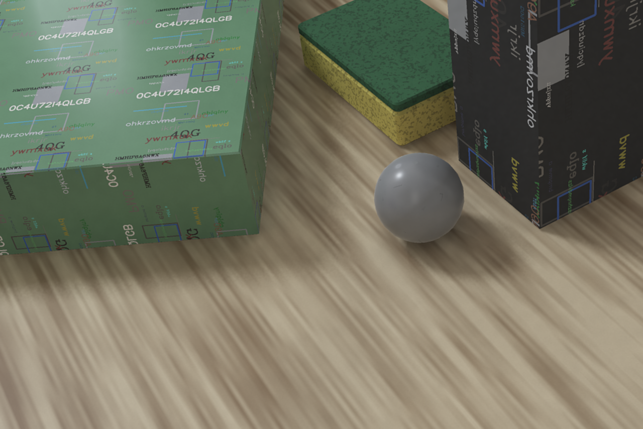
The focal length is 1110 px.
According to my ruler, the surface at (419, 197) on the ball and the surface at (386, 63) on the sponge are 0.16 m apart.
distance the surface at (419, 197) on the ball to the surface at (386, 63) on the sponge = 0.16 m
